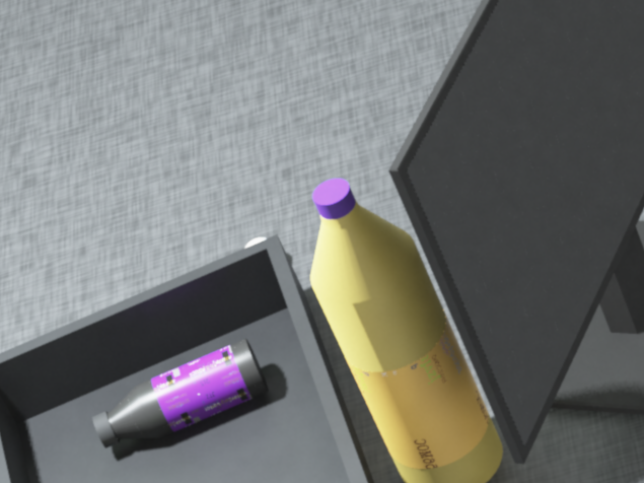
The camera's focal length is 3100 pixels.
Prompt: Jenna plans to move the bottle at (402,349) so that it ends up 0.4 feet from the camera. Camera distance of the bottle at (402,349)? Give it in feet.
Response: 8

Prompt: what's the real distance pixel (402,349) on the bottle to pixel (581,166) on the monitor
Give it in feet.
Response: 0.7

